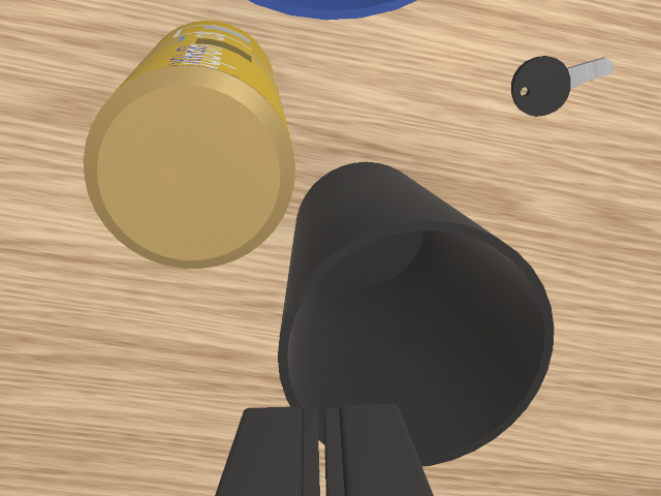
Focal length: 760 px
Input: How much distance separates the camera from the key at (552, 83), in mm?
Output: About 323 mm.
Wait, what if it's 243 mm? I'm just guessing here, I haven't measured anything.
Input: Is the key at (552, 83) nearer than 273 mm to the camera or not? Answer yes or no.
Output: No.
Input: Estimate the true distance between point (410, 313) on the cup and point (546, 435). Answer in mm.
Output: About 128 mm.
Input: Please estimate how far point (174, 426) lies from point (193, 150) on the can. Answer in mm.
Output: About 219 mm.
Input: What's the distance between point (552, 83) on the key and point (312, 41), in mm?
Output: About 103 mm.
